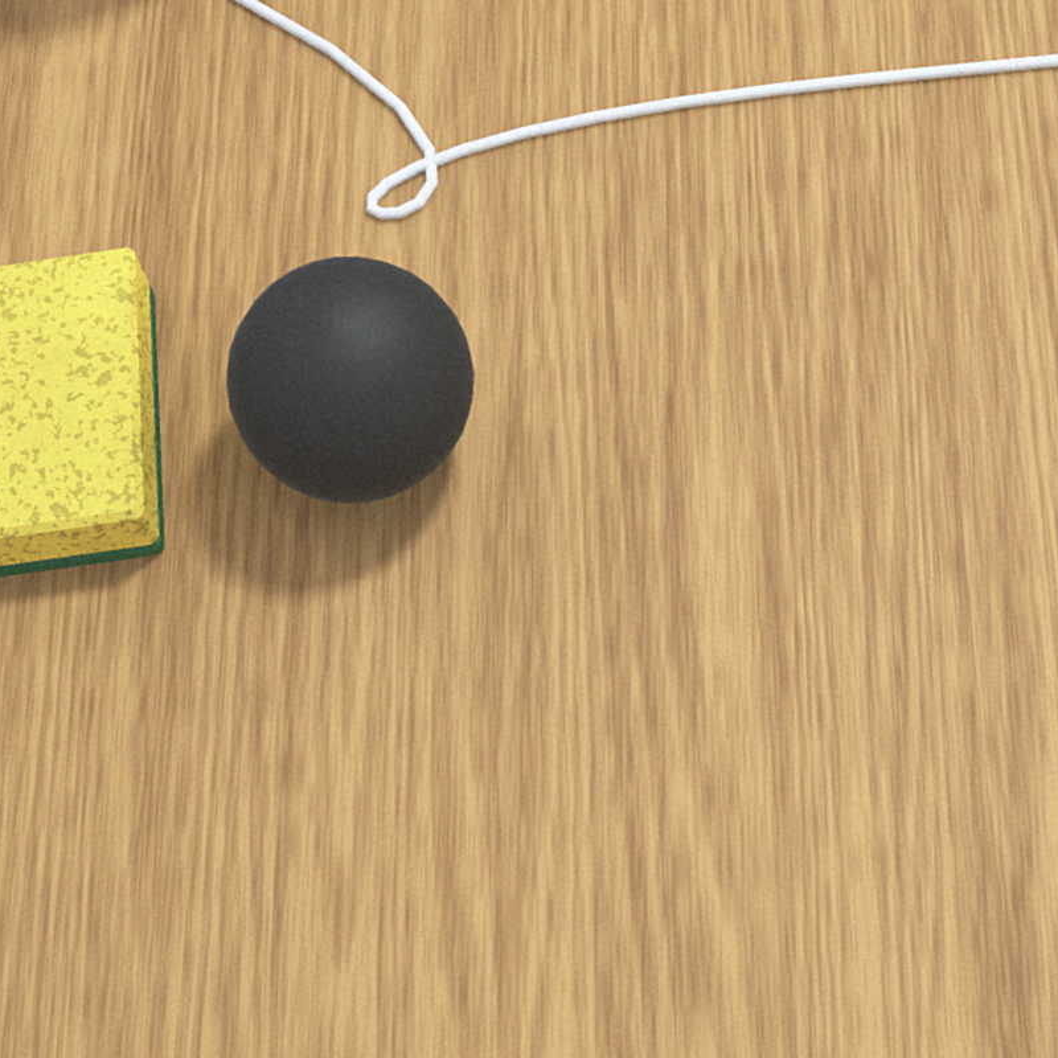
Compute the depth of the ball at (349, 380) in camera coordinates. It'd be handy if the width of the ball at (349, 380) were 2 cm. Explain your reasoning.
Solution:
Physical size ≈ 6.5 cm
Opposite edges: (226, 380), (474, 380)
Size in the image = 474 - 226 = 248 px
Focal length ≈ 2650 px
Distance = focal length × physical size / size in the image = 2650 × 6.5 / 248 = 69.5 cm
